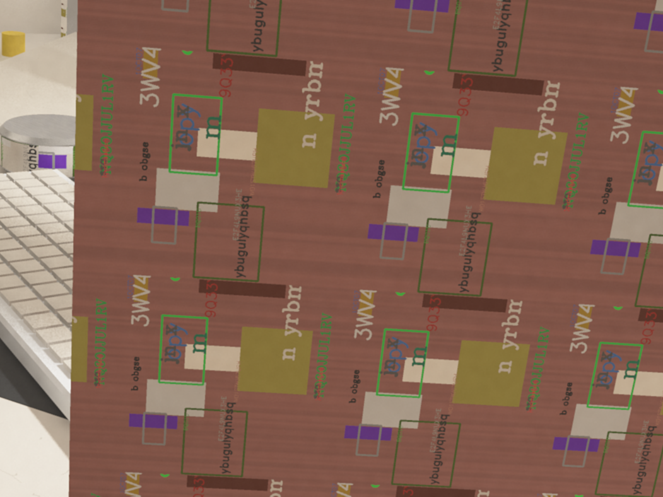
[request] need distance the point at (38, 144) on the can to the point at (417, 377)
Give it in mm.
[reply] Looks like 584 millimeters.
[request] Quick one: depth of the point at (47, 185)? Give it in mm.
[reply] It's 809 millimeters away.
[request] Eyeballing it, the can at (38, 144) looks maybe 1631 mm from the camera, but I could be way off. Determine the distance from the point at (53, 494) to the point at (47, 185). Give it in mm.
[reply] approx 378 millimeters
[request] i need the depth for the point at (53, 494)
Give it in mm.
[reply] I'd estimate 475 millimeters.
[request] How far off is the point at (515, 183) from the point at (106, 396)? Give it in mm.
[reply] Close to 139 millimeters.
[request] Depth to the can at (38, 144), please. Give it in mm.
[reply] The can at (38, 144) sits about 855 millimeters away.
